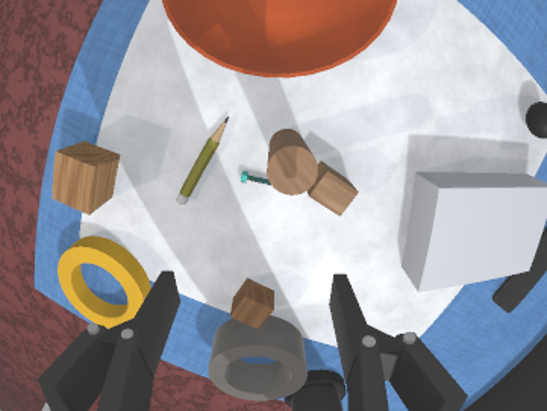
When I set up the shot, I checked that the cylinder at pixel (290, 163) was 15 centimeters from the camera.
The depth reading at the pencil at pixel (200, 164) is 21.7 centimeters.
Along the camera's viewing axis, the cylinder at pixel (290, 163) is 15 centimeters out.
